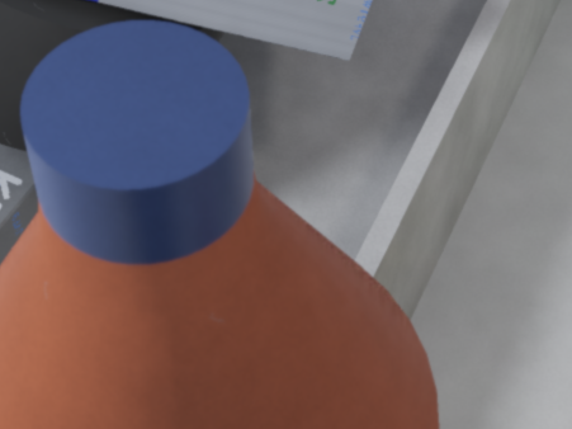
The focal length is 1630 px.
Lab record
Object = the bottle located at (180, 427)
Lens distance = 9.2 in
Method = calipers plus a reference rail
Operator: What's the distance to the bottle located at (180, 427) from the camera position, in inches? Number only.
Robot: 9.2
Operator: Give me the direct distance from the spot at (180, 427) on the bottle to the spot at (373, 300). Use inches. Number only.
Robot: 1.9
